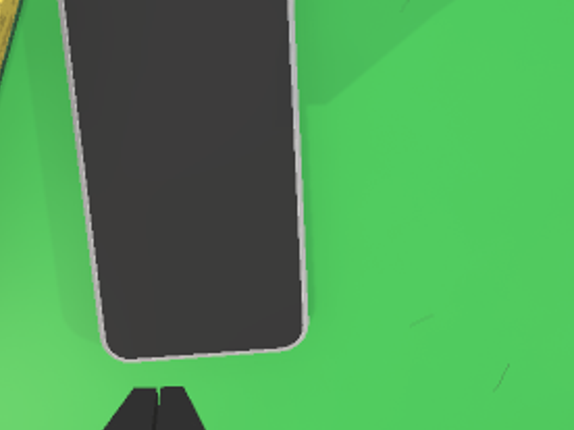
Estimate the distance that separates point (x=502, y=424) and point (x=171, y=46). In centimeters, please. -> 17.3
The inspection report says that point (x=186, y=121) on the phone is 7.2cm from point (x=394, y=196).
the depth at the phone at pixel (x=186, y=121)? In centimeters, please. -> 25.8
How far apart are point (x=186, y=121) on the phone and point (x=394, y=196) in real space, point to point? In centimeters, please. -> 7.2
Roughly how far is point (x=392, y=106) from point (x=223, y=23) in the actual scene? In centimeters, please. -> 5.9
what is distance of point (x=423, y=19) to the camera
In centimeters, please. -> 26.6
